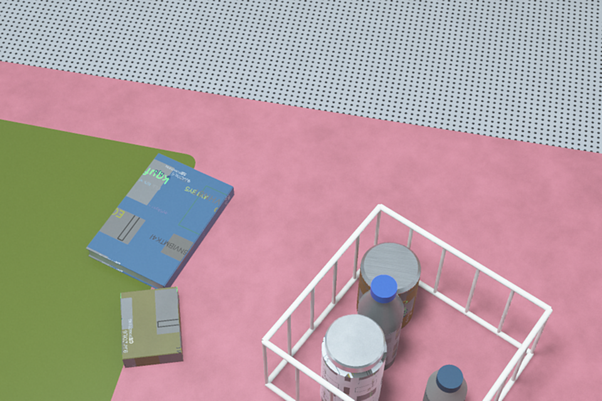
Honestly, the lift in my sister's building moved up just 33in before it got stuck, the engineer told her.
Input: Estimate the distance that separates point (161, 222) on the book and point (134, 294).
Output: 4.6in
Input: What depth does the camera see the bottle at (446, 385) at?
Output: 45.6in
